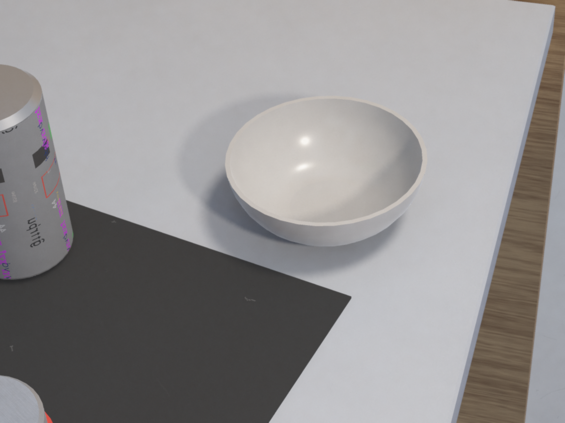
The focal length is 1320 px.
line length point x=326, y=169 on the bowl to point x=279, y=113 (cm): 4.9
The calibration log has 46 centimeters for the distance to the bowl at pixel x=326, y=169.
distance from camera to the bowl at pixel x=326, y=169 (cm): 46
